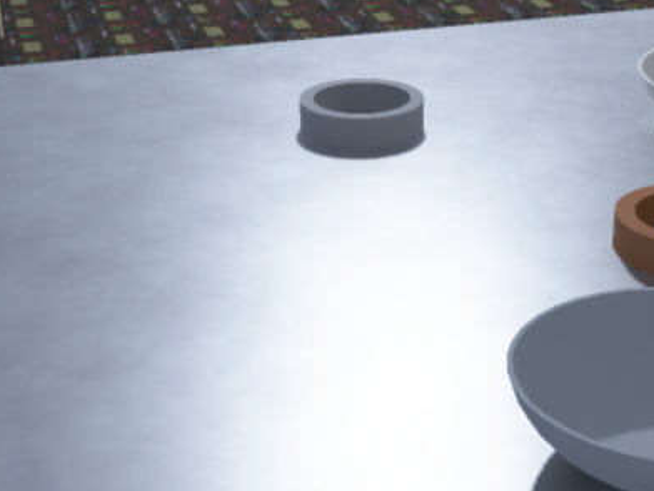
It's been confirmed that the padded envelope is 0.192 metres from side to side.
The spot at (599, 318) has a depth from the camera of 0.747 metres.
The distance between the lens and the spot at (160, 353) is 0.804 metres.
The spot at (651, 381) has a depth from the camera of 0.739 metres.
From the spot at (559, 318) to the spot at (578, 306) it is 0.014 metres.
